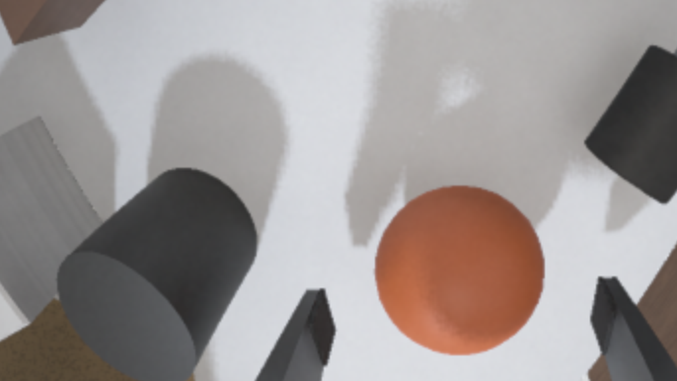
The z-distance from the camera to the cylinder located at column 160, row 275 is 9.9 cm.
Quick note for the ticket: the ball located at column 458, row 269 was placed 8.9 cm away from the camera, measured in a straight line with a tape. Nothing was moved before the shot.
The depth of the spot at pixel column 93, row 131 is 14.1 cm.
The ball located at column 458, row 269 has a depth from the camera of 8.9 cm.
